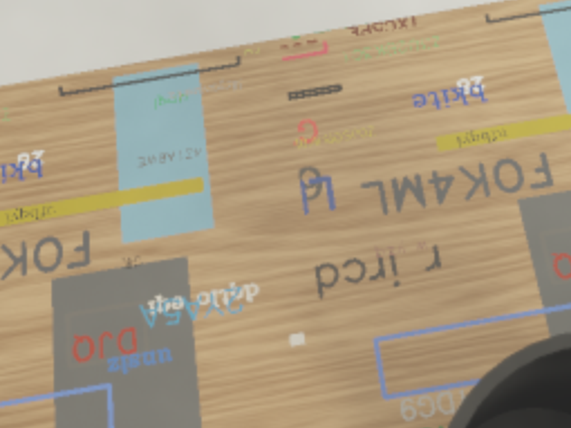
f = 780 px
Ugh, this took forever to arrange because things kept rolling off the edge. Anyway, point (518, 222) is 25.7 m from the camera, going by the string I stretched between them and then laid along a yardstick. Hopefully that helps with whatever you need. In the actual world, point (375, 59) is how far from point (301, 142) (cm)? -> 4.2 cm
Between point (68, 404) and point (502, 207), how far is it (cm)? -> 15.7 cm
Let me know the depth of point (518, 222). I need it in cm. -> It looks closer to 25.7 cm, so I'd double-check that 25.7 m.
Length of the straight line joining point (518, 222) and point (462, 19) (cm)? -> 8.3 cm
